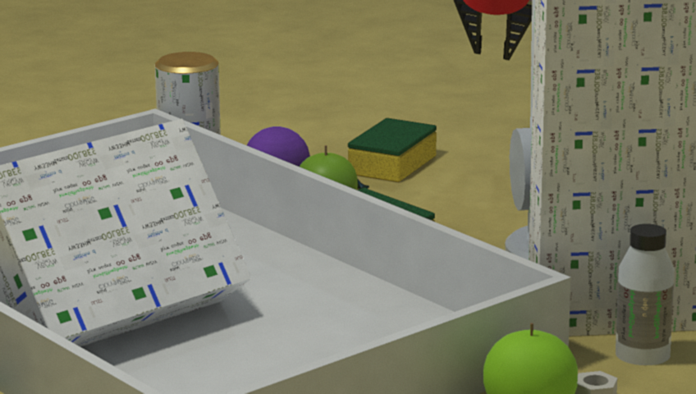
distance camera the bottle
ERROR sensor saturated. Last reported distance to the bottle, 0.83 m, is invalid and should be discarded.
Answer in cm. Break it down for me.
True size: about 4.5 cm
Opposite edges: (618, 293), (672, 295)
Size in pixels = sqrt((672 - 618)^2 + (295 - 293)^2) = 54 px
Focal length: about 2170 px
Distance from the camera = focal length * true size / size in pixels = 2170 * 4.5 / 54 = 180.8 cm
